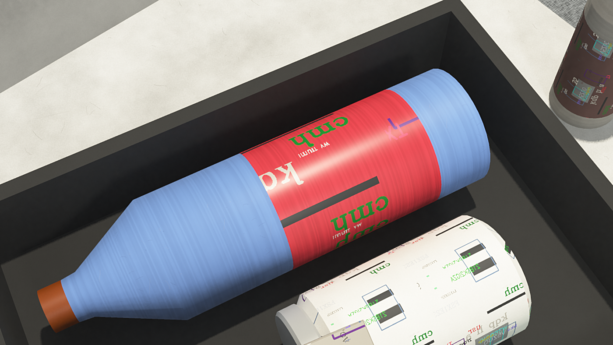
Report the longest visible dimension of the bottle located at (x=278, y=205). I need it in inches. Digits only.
12.3

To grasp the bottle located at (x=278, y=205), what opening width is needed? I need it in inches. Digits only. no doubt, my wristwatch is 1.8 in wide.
3.3

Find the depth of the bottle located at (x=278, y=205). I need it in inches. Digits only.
20.3

